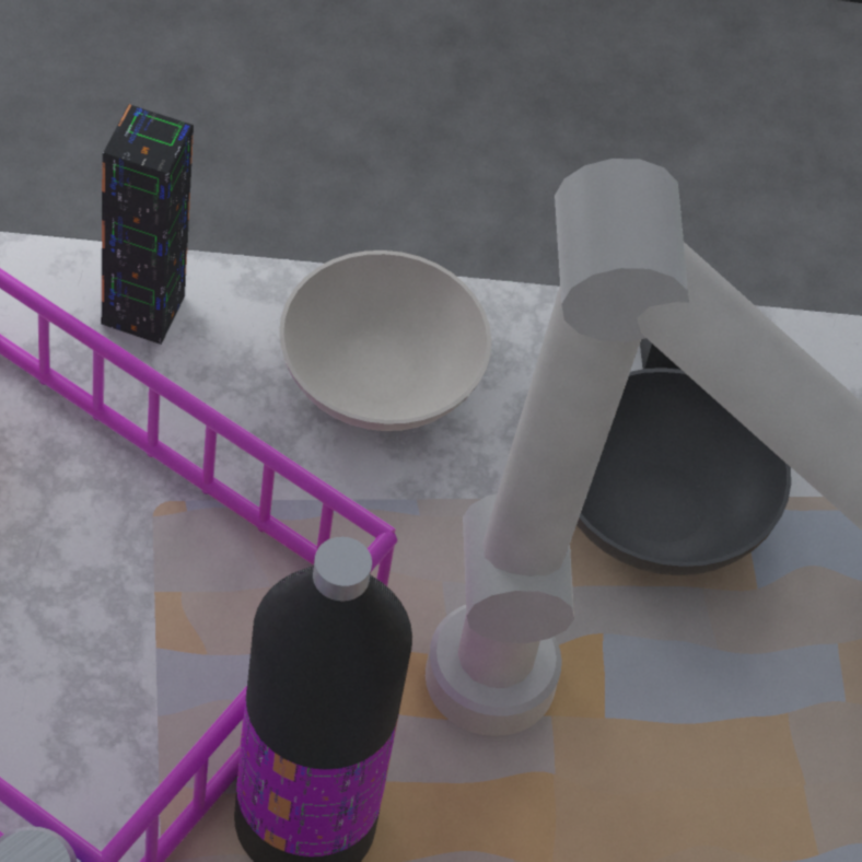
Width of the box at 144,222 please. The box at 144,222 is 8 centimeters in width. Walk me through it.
Actual size = 8.0 cm (given)
Answer: 8.0 cm
